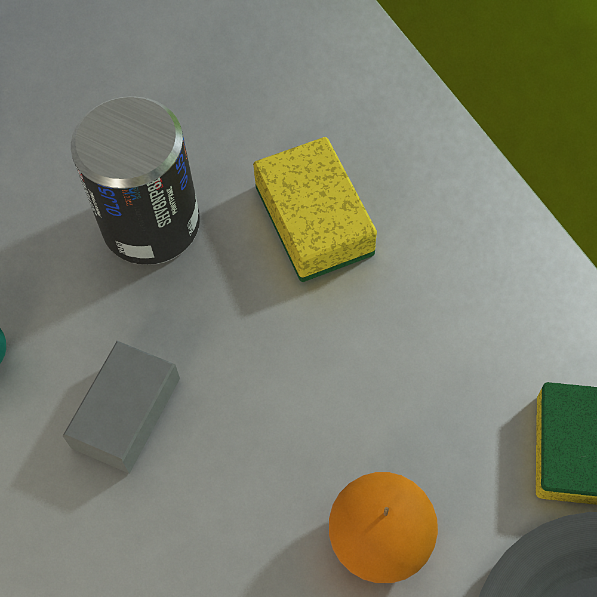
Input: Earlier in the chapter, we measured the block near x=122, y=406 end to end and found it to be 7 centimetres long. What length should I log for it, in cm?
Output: 7
